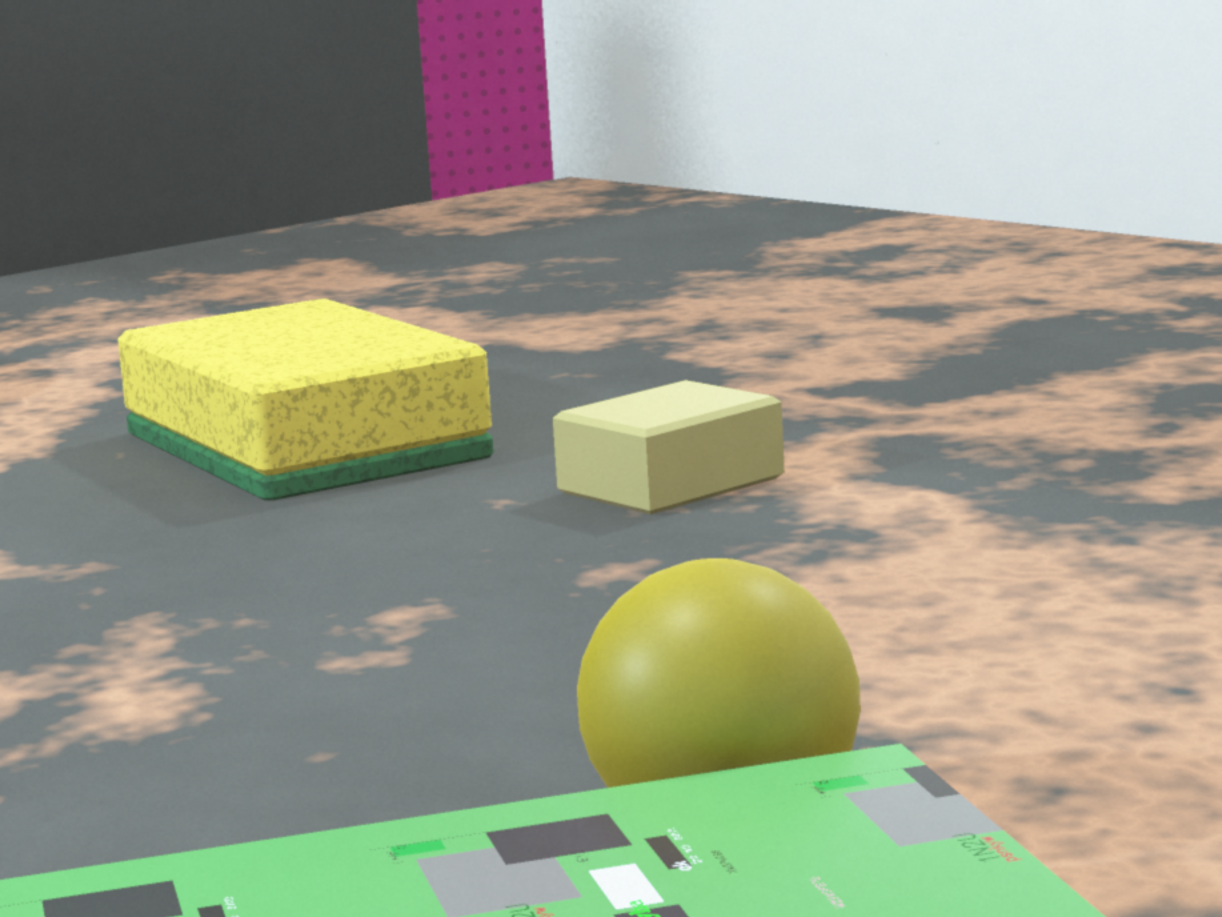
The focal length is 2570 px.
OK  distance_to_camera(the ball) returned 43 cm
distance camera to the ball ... 43 cm.
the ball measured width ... 5 cm.
